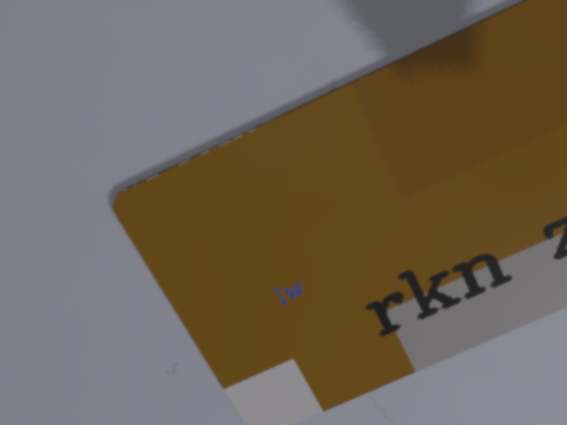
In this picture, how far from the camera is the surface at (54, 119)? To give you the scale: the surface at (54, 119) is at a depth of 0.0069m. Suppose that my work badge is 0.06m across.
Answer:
It looks closer to 0.112m, so I'd double-check that 0.0069m.
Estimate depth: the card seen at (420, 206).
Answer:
0.121m
